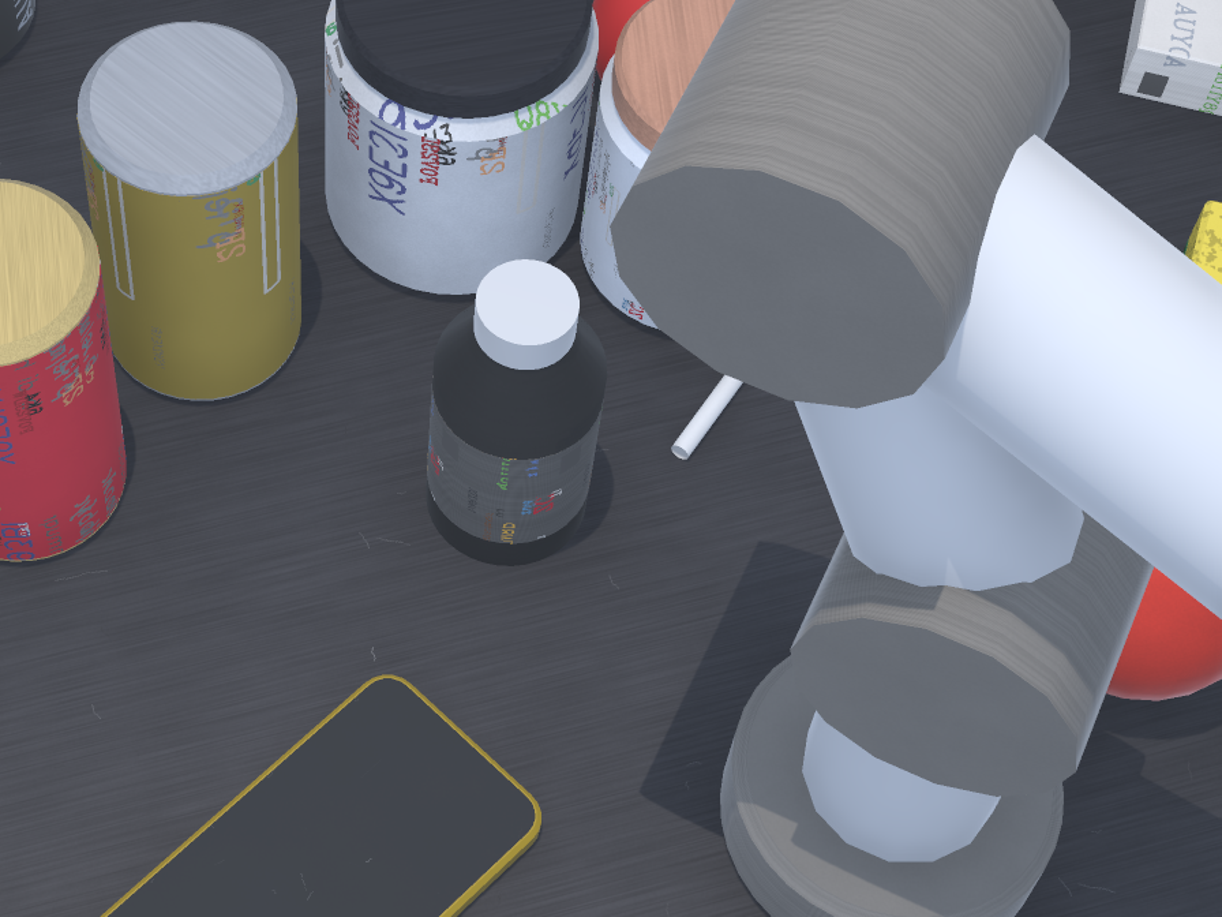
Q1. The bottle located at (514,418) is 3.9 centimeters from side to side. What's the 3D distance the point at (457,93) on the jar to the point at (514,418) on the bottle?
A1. roughly 8.2 centimeters

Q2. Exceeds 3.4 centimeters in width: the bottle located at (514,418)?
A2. yes

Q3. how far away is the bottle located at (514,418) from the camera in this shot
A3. roughly 59.3 centimeters

